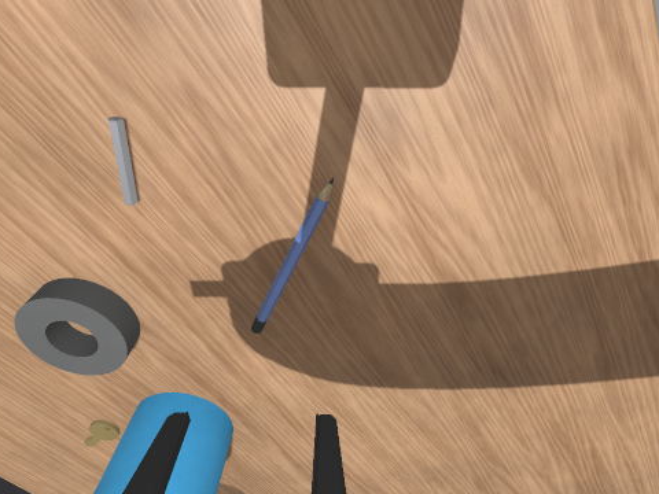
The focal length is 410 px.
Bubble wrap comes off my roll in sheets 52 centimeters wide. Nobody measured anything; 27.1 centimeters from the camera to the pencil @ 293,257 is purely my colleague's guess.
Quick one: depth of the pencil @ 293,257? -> Around 22.7 centimeters
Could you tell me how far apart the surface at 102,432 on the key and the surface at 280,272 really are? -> Around 23.8 centimeters
